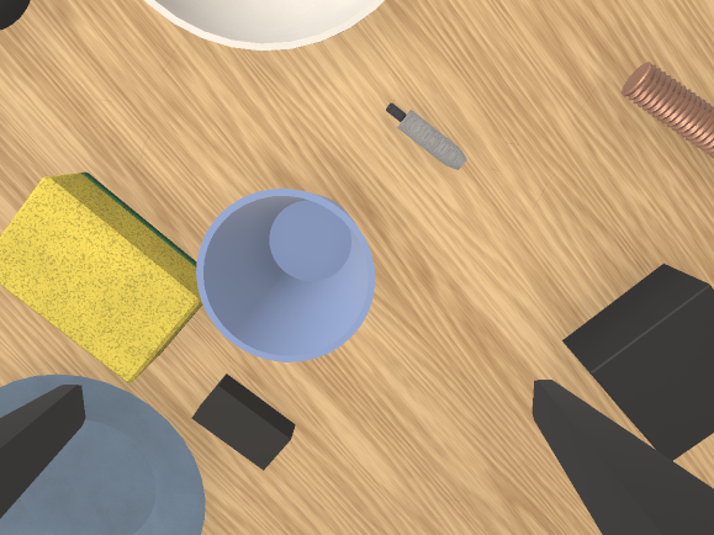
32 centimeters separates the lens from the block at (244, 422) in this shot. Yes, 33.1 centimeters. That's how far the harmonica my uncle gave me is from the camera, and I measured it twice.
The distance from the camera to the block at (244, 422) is 32 centimeters.
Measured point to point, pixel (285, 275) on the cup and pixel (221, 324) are 7.9 centimeters apart.
